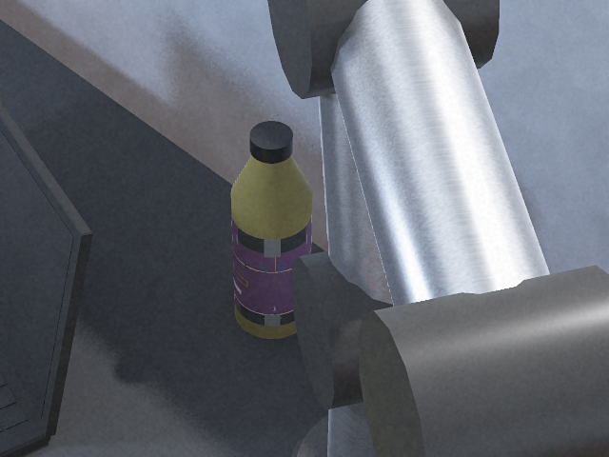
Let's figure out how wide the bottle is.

0.057 m, roughly.

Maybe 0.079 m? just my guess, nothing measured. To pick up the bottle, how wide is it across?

It's about 0.057 m across.

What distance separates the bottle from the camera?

Roughly 1.013 m.

